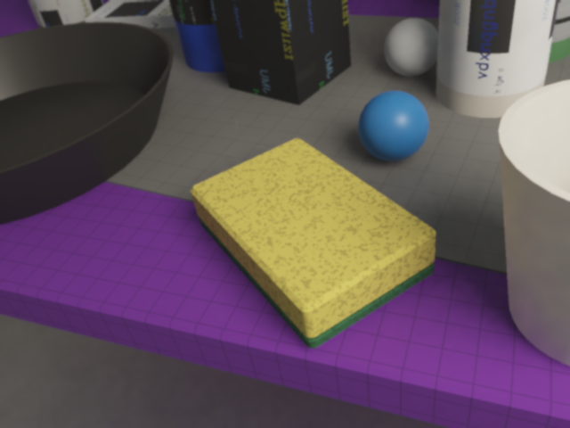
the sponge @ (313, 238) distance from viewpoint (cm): 23.5
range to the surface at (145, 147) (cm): 36.8
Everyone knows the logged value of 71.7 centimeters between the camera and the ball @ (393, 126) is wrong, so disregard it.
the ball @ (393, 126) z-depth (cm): 28.8
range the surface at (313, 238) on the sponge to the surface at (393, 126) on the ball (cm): 9.1
